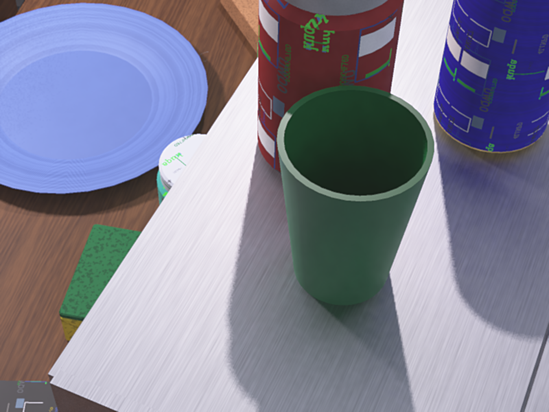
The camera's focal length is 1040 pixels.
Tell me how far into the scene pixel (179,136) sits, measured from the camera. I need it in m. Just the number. 0.97
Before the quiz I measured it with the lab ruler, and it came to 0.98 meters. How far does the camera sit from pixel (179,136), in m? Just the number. 0.98
